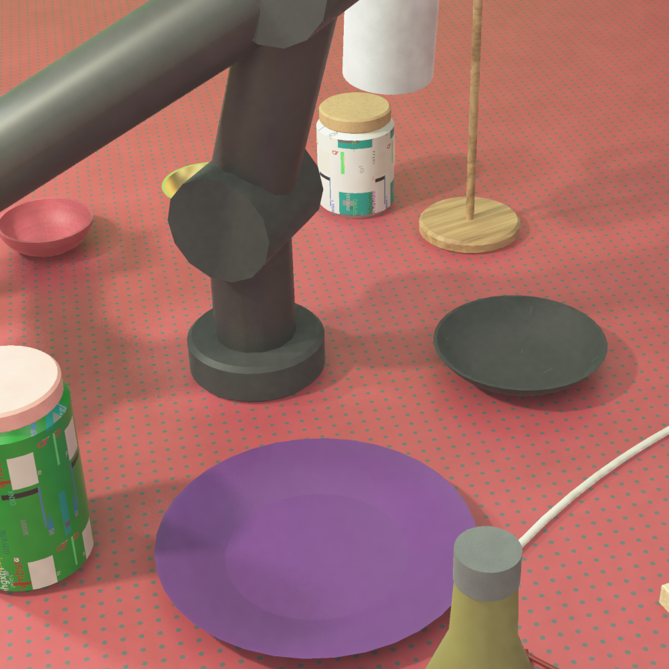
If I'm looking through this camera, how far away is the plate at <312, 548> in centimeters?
~90.4 centimeters.
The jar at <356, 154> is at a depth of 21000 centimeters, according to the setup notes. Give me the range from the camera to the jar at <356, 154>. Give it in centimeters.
Roughly 127.5 centimeters. The 21000 centimeters figure must have the wrong number or unit.
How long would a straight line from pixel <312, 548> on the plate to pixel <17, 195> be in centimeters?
~32.4 centimeters.
